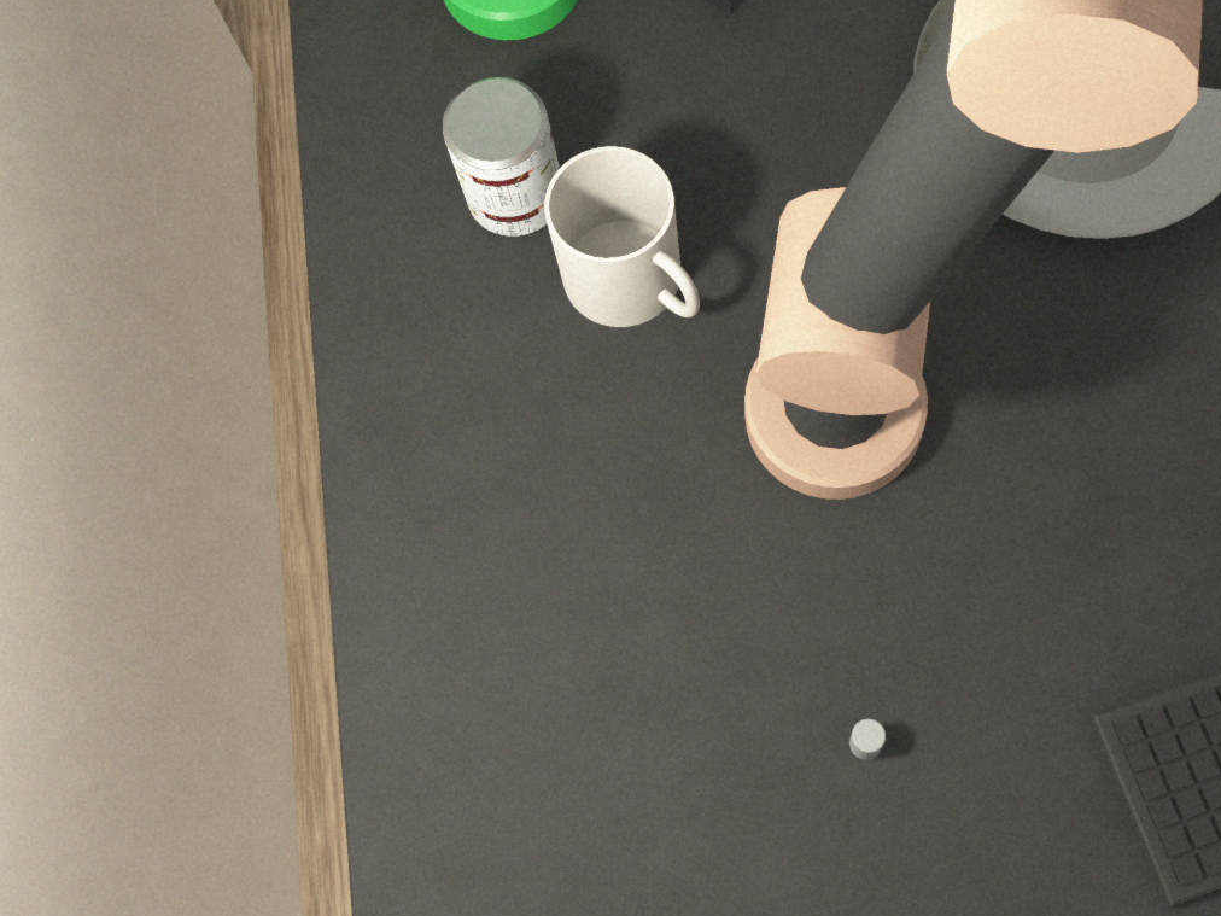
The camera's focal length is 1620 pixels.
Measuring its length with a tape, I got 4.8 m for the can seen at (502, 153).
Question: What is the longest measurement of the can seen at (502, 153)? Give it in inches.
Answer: I think there's been a mix-up: it looks like 4.8 inches, not 4.8 m.

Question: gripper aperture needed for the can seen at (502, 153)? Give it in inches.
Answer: 2.8 inches.

